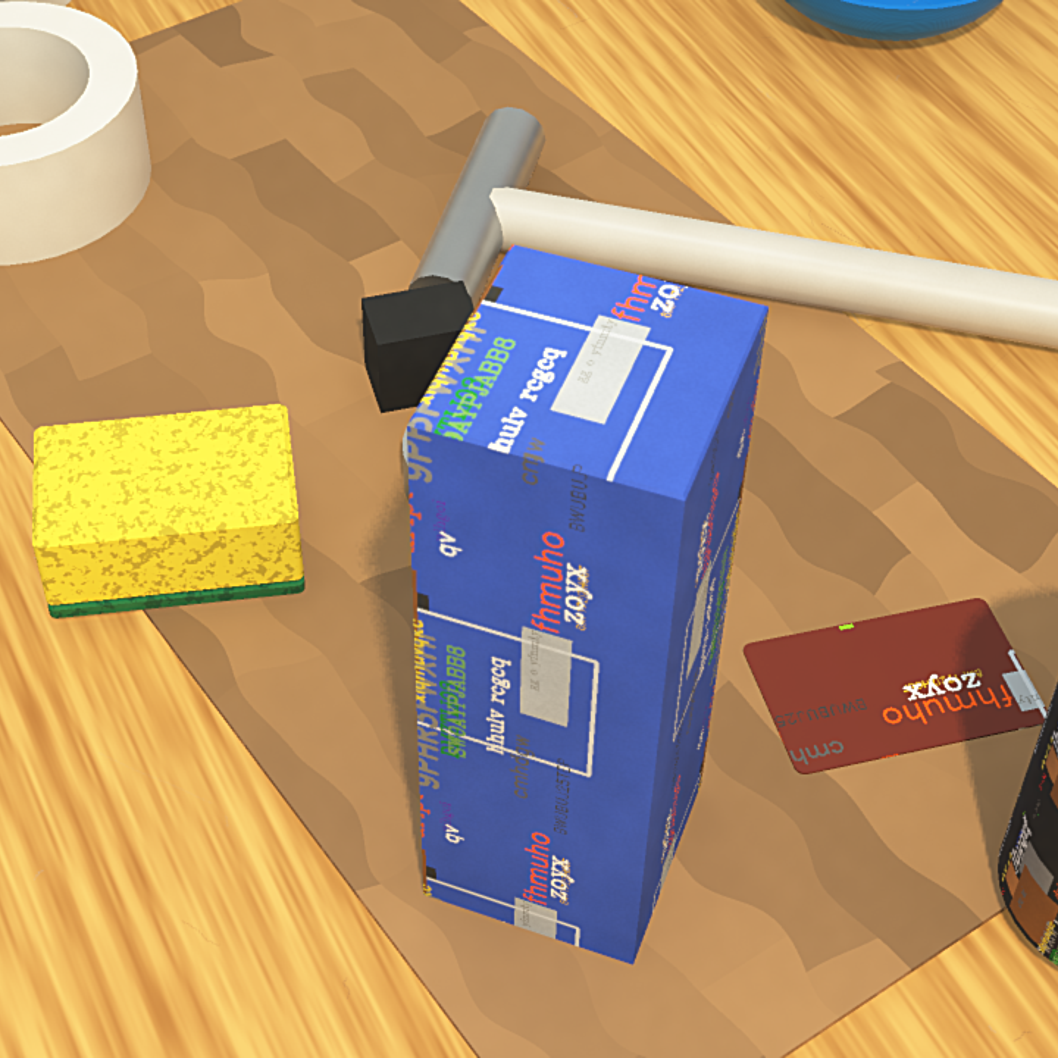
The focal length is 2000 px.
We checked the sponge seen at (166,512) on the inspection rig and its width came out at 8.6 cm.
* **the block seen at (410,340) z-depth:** 71.8 cm
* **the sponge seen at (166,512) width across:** 8.6 cm
